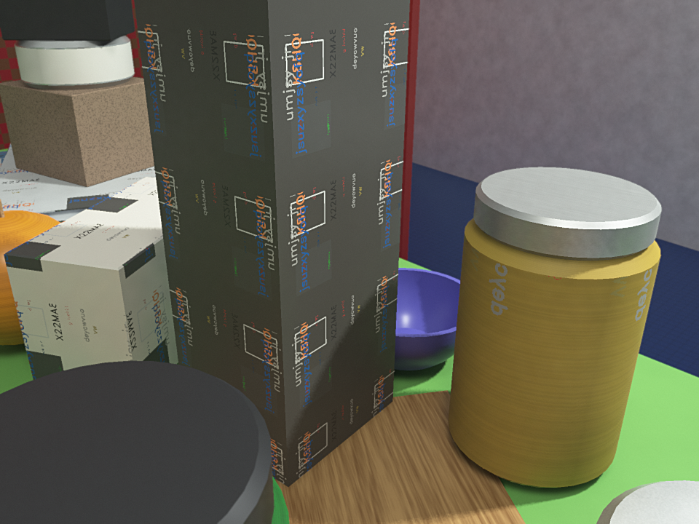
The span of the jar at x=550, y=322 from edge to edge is 7.2 centimeters.
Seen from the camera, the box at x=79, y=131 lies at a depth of 49 centimeters.
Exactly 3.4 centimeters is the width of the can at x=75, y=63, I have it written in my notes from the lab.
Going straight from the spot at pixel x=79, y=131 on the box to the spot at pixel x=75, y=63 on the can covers 4.9 centimeters.
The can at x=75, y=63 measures 3.4 centimeters across.
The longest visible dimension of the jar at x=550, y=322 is 13.5 centimeters.
